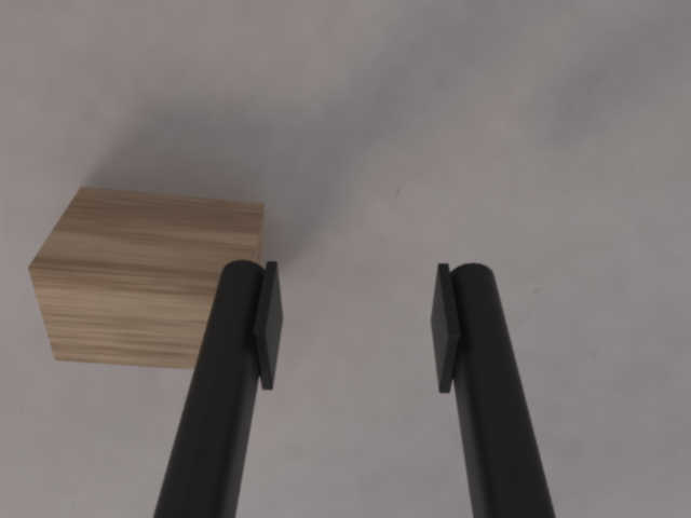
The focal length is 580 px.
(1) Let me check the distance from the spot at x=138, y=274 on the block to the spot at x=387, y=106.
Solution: around 6.8 centimeters
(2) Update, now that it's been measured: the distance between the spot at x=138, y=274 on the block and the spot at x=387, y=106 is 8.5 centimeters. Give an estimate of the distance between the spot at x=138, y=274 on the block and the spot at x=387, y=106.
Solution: 8.5 centimeters
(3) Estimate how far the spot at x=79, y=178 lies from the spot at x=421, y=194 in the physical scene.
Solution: around 11 centimeters
